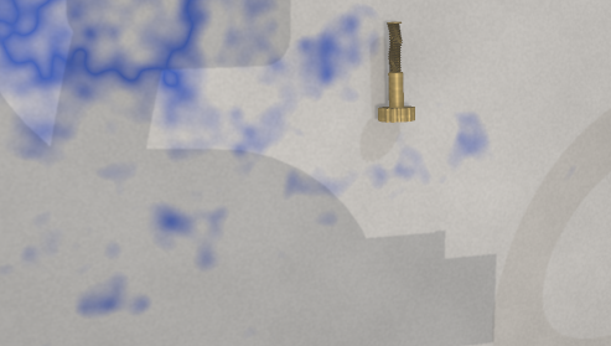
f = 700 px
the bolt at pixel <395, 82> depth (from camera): 5.2 inches
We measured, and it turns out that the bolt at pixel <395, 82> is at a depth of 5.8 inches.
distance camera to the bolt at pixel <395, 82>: 5.8 inches
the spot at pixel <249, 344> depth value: 6.1 inches
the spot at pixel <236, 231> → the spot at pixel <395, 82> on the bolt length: 1.8 inches
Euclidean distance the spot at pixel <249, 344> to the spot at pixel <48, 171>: 2.2 inches
